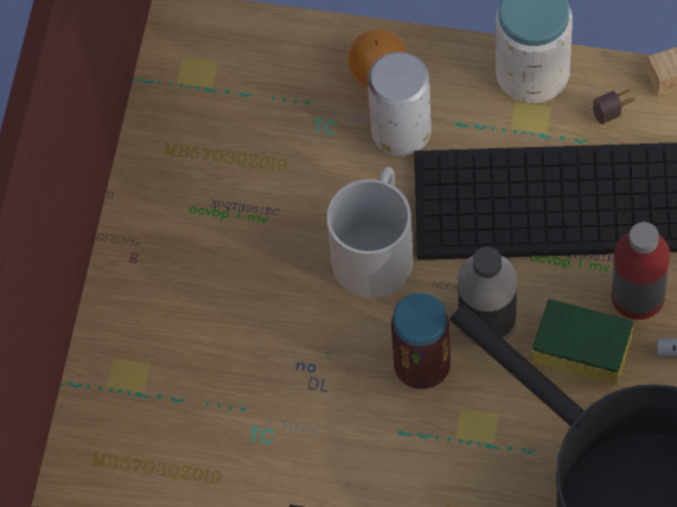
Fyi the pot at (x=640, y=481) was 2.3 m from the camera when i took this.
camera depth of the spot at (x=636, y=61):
2.5 m
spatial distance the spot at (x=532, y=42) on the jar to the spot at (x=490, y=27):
0.7 m
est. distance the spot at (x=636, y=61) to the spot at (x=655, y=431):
0.3 m
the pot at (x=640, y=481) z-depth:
2.3 m
